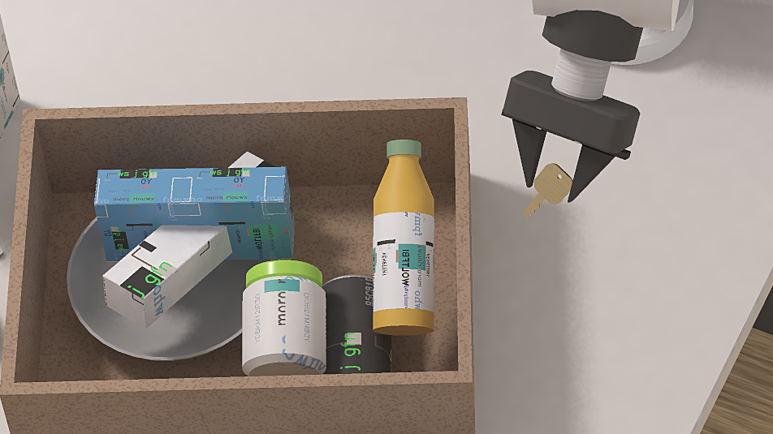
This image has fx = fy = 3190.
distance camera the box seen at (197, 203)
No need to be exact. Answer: 280 centimetres.
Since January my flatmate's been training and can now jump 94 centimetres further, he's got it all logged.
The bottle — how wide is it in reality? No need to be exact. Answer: 5 centimetres.
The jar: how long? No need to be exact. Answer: 10 centimetres.
